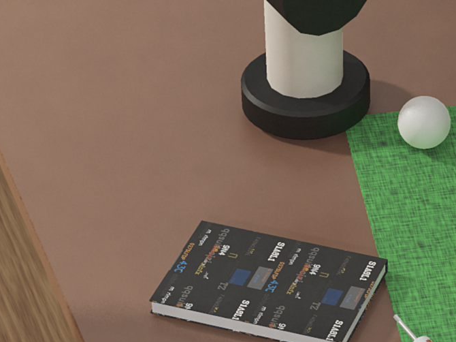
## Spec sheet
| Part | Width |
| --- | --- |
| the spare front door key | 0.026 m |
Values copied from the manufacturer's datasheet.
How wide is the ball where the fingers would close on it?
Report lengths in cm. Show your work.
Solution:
Distance ≈ 255.0 cm
Endpoints: (398, 122), (450, 122)
Apparent size = 450 - 398 = 52 px
Focal length ≈ 2550 px
Physical size = distance · apparent size / focal length = 255.0 · 52 / 2550 = 5.2 cm
